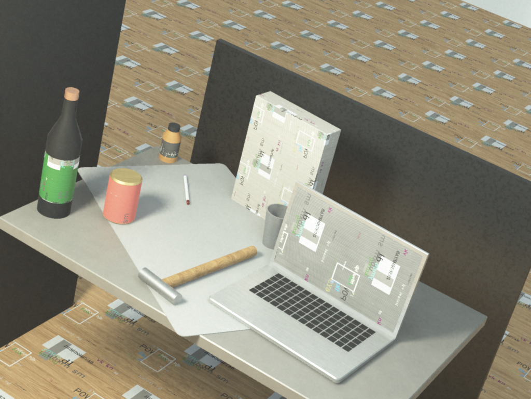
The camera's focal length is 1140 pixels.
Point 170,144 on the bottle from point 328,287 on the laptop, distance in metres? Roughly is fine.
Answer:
0.6 m
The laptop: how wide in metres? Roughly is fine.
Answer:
0.3 m
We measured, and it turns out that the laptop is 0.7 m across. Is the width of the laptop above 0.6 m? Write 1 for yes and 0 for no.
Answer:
1
